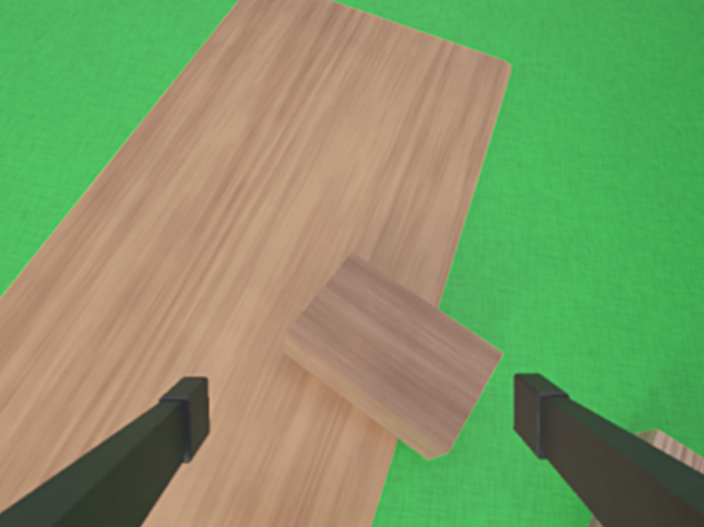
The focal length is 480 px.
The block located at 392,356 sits 25.6 cm from the camera.
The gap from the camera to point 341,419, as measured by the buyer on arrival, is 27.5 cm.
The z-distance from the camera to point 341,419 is 27.5 cm.
